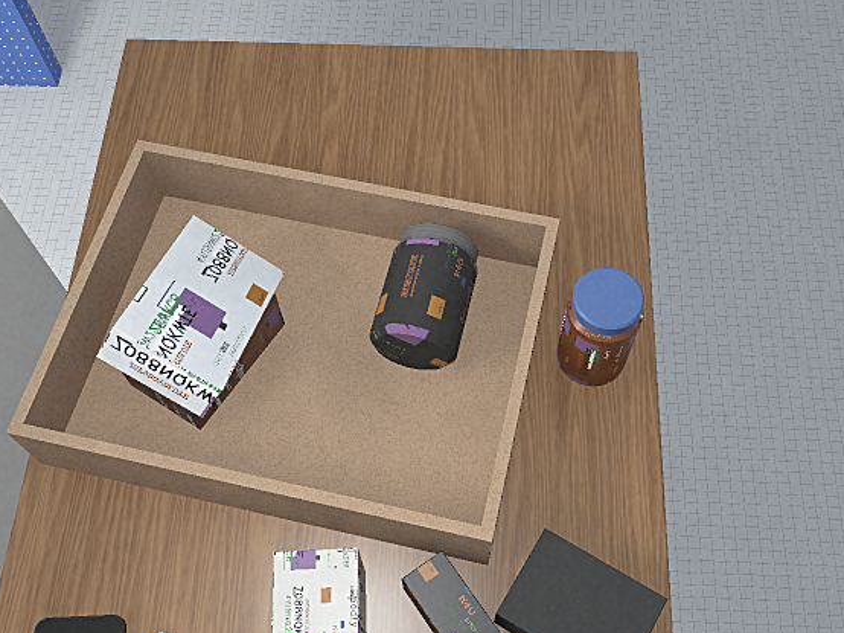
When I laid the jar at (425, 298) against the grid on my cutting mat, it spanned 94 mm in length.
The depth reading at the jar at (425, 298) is 603 mm.
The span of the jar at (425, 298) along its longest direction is 94 mm.
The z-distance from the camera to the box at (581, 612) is 550 mm.
